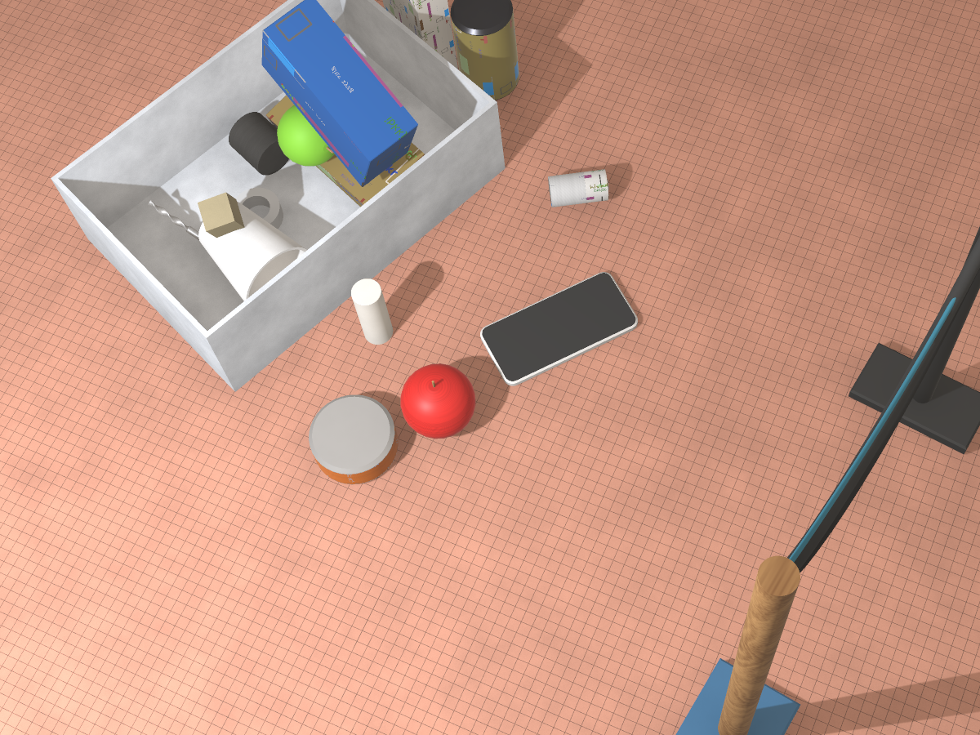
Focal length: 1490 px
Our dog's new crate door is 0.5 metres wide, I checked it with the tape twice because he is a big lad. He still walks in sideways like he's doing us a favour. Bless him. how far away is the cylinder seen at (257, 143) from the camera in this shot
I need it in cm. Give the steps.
Real span ≈ 6.9 cm
Edge pixels: (236, 121), (283, 165)
Apparent span = √((283 − 236)² + (165 − 121)²) = 64 px
Depth = focal length × real span ÷ apparent span = 1490 × 6.9 ÷ 64 = 160.6 cm
